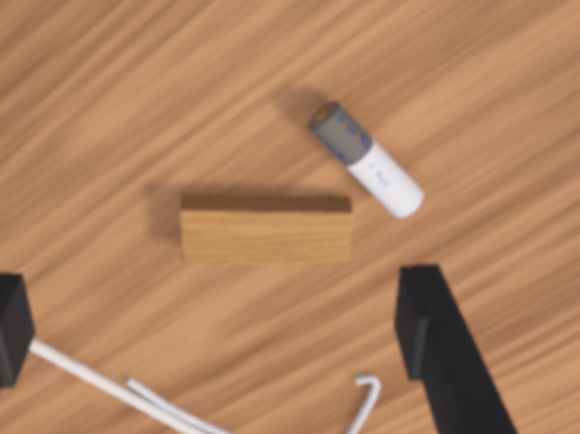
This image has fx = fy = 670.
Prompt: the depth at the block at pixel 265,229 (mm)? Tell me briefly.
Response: Approximately 330 millimetres.

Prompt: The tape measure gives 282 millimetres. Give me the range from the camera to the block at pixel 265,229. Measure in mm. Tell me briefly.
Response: 282 millimetres from the camera.

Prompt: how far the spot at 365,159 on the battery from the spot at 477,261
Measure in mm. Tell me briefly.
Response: 86 millimetres

